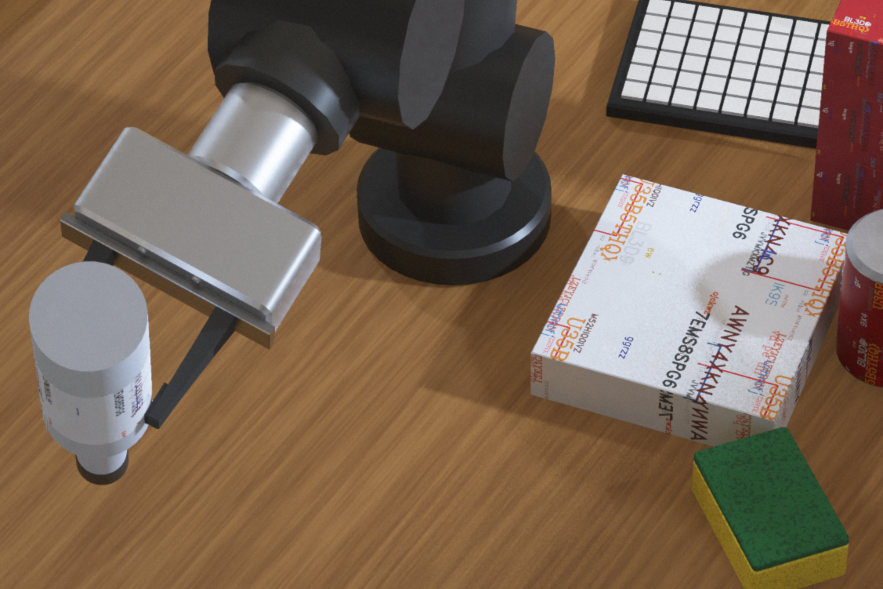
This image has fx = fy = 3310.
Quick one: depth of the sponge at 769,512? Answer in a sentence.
That's 7.1 ft.
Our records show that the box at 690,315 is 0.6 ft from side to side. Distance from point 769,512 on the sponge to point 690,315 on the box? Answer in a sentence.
I get 0.6 ft.
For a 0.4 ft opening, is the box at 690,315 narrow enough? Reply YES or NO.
NO.
